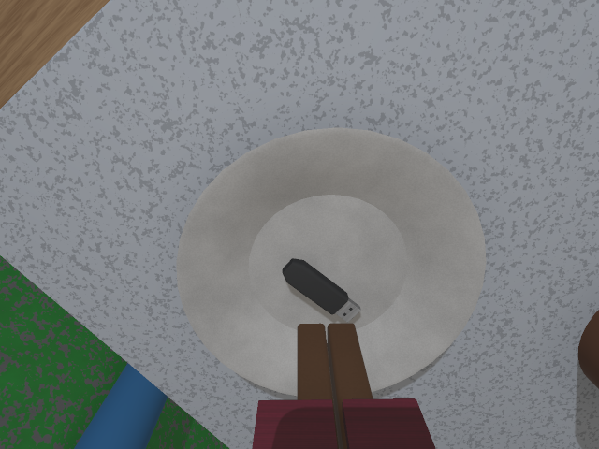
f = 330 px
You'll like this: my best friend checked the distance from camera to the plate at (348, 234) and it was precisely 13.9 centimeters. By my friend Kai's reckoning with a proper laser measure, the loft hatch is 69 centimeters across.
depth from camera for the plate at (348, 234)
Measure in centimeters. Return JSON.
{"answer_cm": 13.9}
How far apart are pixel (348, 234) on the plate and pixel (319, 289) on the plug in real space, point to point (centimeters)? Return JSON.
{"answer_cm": 2.7}
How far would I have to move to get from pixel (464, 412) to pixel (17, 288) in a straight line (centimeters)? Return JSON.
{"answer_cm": 49.1}
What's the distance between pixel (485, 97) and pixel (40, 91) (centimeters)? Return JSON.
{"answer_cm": 16.4}
